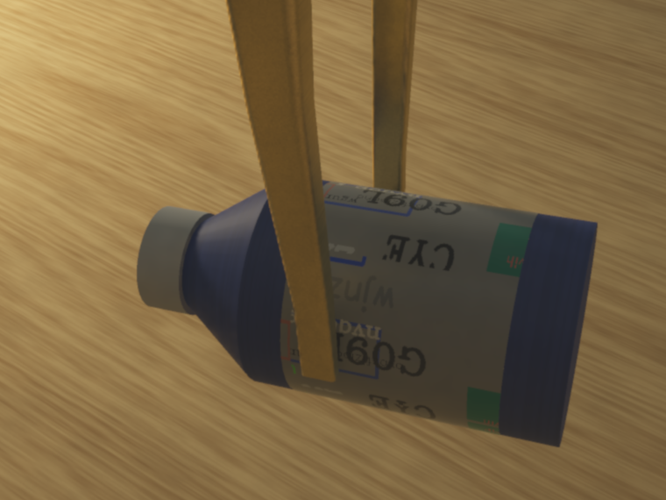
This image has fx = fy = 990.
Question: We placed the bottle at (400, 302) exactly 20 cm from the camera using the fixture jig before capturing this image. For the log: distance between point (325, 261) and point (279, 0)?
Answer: 5.7 cm

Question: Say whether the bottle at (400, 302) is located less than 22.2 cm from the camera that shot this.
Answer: yes

